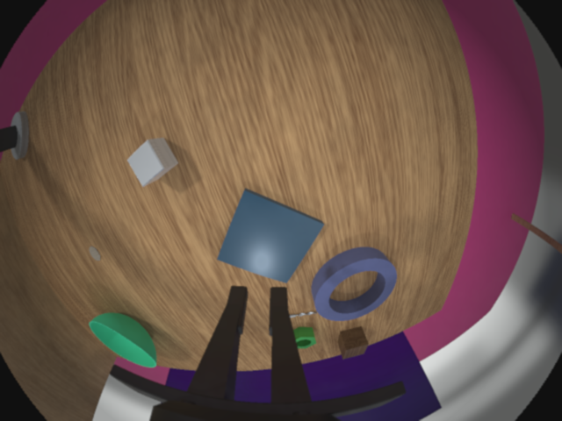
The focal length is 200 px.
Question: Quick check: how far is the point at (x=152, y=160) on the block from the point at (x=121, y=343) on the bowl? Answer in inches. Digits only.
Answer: 16.6

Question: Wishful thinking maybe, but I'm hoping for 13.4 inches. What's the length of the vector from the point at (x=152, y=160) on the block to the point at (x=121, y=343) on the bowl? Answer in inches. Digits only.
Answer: 16.6

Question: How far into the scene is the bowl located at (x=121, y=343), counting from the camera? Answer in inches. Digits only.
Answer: 9.9

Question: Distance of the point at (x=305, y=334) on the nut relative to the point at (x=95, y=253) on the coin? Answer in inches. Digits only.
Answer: 13.6

